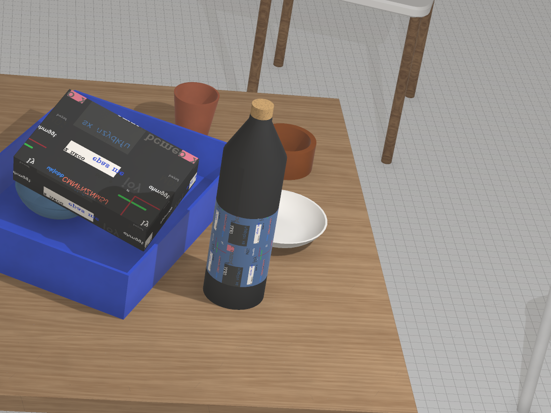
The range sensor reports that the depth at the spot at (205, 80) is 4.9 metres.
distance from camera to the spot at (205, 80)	4.9 metres
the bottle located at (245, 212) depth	2.4 metres
